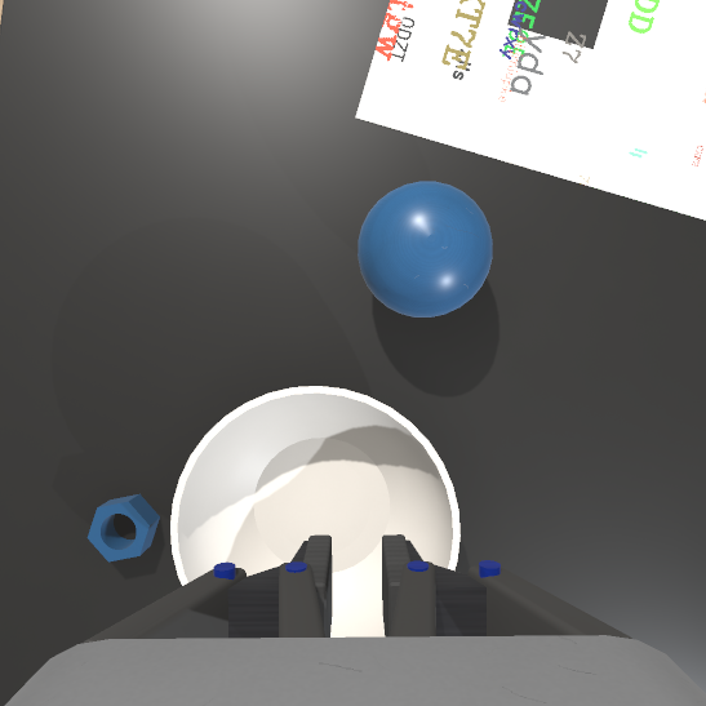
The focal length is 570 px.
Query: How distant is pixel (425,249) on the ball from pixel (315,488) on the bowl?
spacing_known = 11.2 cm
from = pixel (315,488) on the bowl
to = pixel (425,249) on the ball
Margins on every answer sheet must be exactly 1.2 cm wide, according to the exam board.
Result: 11.2 cm
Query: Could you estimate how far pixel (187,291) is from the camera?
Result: about 24.5 cm
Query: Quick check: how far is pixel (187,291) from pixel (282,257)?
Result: about 4.3 cm
